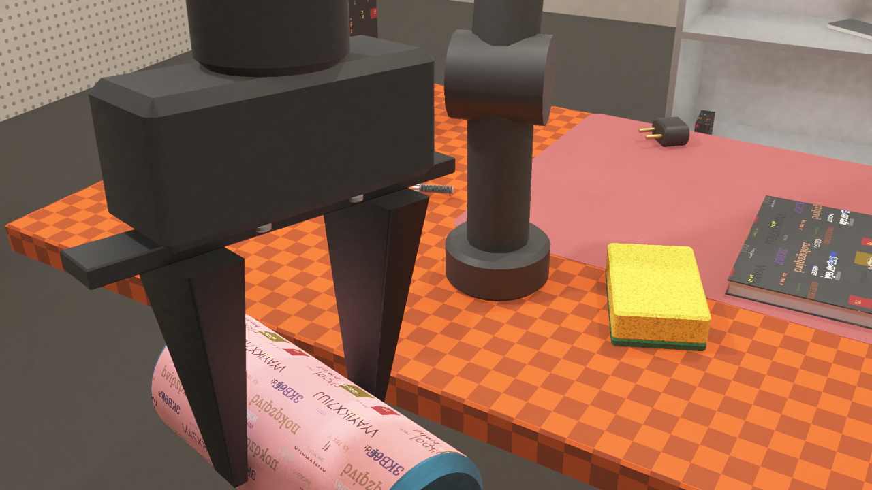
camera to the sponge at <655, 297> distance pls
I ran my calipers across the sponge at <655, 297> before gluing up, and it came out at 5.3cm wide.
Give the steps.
Physical size ≈ 5.3 cm (from the question)
Edge pixels: (607, 294), (706, 299)
Size in the image = √((706 − 607)² + (299 − 294)²) = 99 px
Focal length ≈ 850 px
Depth = focal length × physical size / size in the image = 850 × 5.3 / 99 = 45.5 cm
